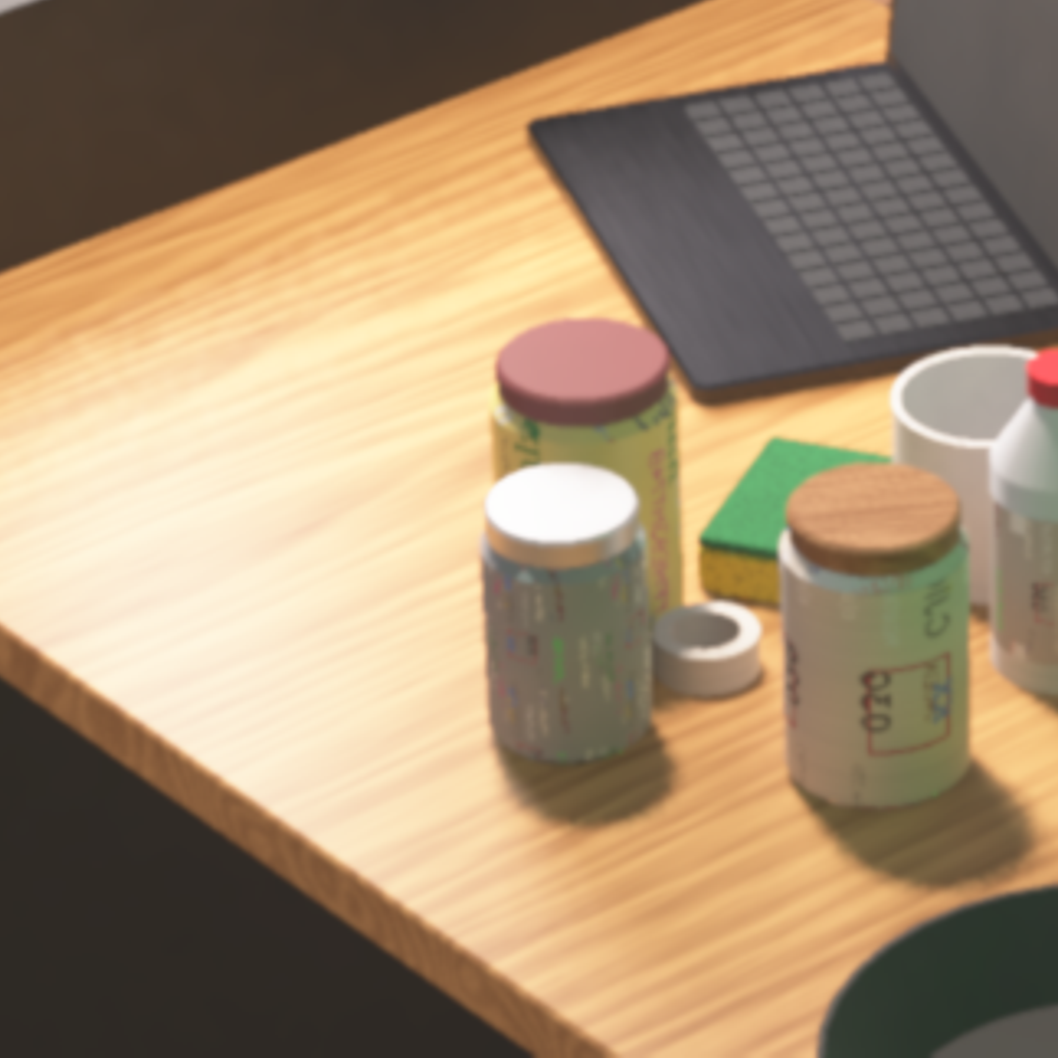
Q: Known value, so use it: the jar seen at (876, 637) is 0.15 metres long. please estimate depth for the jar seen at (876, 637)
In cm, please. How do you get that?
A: True span ≈ 15.0 cm (your figure)
Edge pixels: (874, 463), (874, 807)
Span in the image = 807 - 463 = 344 px
Focal length ≈ 6280 px
Depth = focal length × true span / span in the image = 6280 × 15.0 / 344 = 273.8 cm
